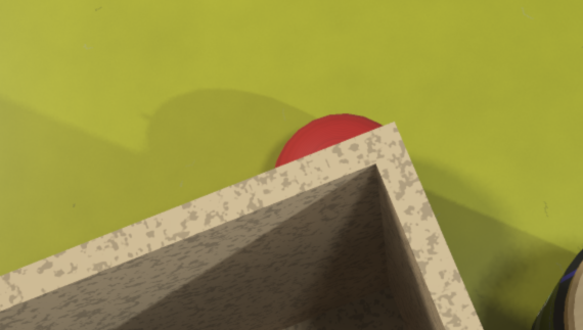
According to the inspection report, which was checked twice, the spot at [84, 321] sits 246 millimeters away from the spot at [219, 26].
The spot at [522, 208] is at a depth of 588 millimeters.
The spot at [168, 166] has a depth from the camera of 611 millimeters.
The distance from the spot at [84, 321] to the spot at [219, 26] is 246 millimeters.
